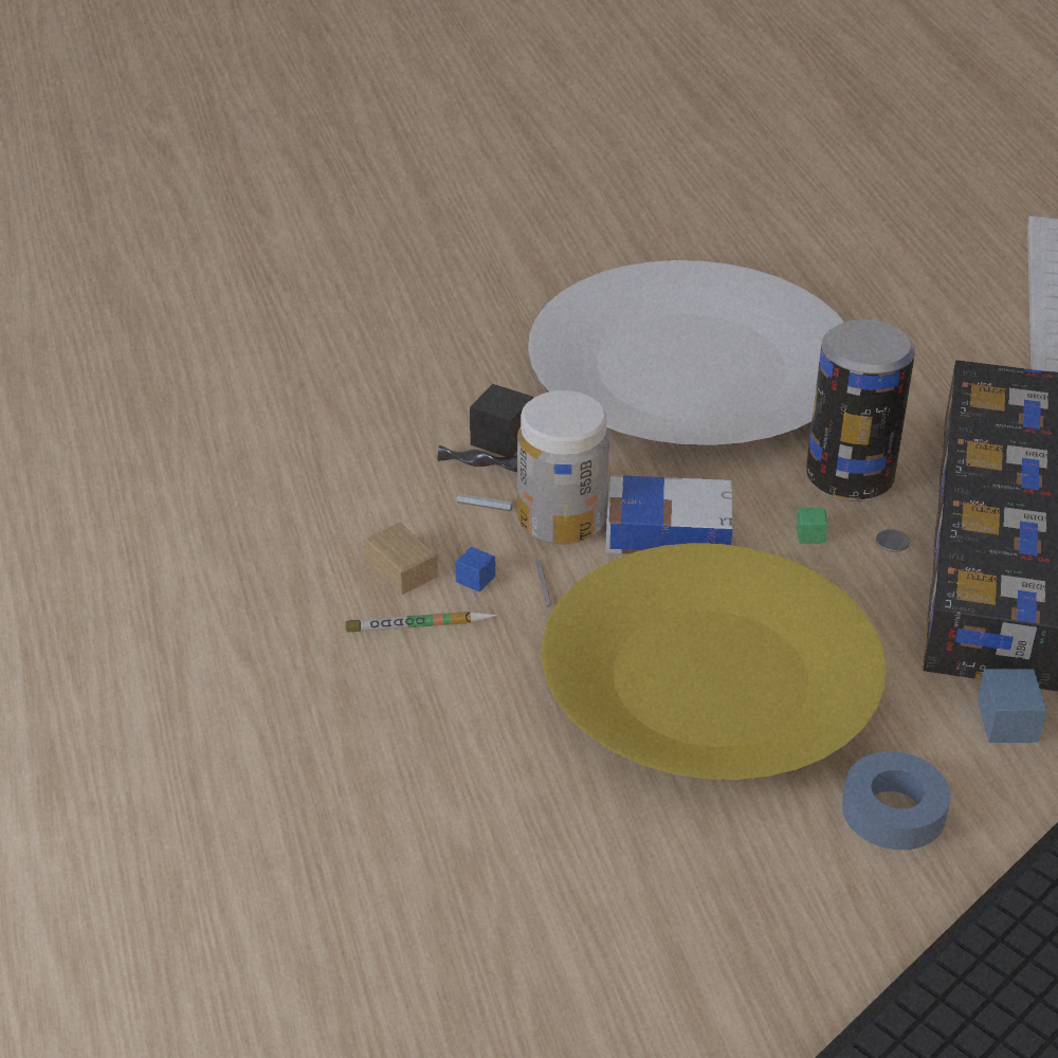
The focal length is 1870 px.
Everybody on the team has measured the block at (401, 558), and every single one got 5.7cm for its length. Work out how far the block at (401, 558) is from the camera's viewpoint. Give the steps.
True span: about 5.7 cm, as given
Opposite edges: (374, 534), (427, 581)
Apparent span = sqrt((427 - 374)^2 + (581 - 534)^2) = 71 px
Depth = focal length * true span / apparent span = 1870 * 5.7 / 71 = 150.1 cm
